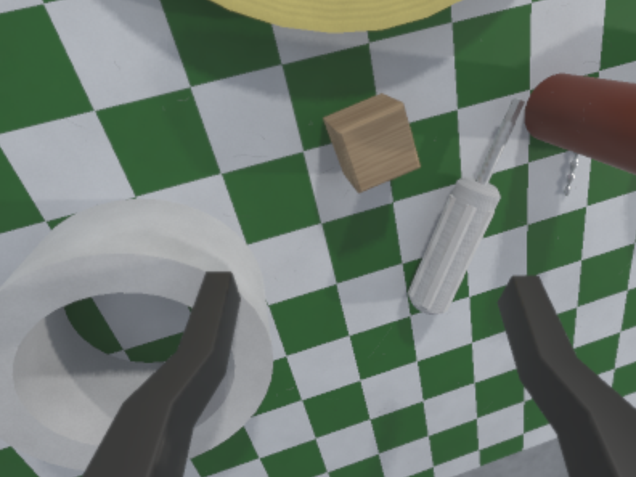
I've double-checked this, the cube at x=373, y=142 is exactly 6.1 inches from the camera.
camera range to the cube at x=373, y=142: 6.1 inches
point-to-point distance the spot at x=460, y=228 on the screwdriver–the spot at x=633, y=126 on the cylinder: 3 inches
